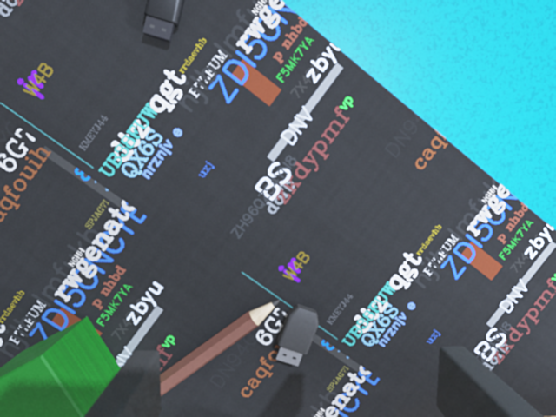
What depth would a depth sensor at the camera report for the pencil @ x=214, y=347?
about 7.4 inches
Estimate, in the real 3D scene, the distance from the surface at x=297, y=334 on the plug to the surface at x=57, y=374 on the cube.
about 4.7 inches
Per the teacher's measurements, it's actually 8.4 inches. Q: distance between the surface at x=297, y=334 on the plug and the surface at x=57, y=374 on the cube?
8.4 inches
